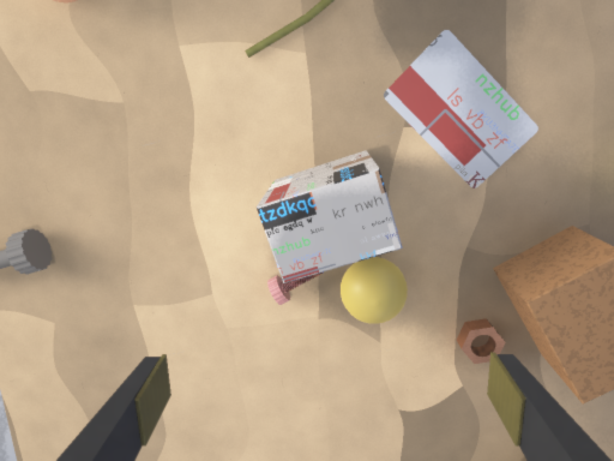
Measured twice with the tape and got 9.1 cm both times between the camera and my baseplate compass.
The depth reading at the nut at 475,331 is 32.4 cm.
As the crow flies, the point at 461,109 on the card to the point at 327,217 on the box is 12.8 cm.
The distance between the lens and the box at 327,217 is 23.3 cm.
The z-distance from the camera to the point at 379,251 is 23.7 cm.
